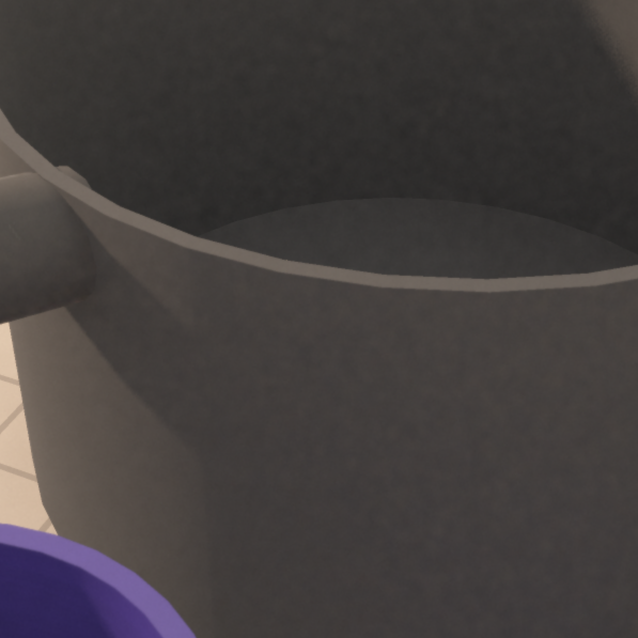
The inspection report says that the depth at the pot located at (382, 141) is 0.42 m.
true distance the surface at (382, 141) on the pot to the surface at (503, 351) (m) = 0.189
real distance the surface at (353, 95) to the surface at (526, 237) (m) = 0.06
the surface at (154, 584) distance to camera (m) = 0.299
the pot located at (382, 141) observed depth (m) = 0.42
